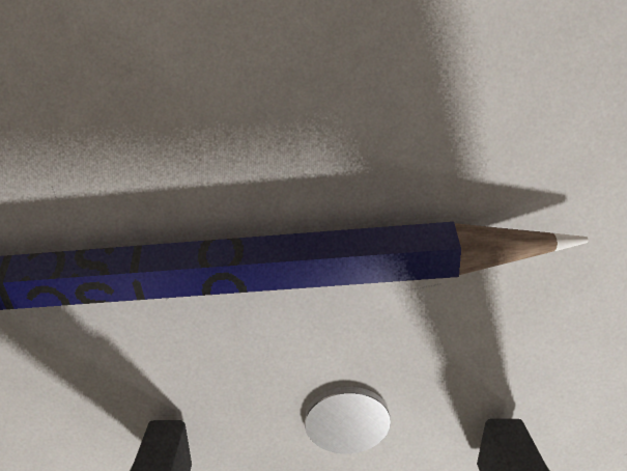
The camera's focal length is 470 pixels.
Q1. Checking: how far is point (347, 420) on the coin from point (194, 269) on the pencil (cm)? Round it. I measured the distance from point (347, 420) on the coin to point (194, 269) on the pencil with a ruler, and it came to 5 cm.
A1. 5 cm

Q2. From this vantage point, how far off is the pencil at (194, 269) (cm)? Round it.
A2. It's 7 cm away.

